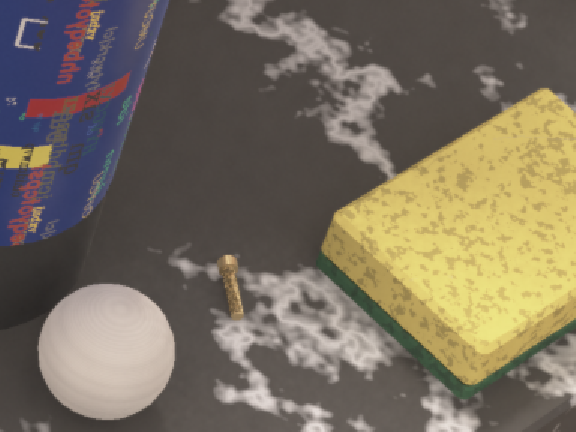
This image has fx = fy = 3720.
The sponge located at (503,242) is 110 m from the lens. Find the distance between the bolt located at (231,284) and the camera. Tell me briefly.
Roughly 113.4 cm.
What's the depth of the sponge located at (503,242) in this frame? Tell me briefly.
110 m can't be right. It looks like about 114.6 cm.
